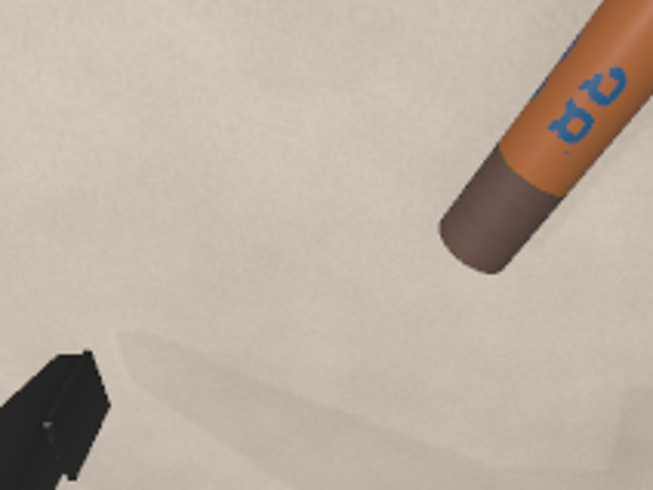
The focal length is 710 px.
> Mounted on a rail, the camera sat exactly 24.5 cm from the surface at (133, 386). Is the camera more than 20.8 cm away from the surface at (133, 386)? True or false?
true
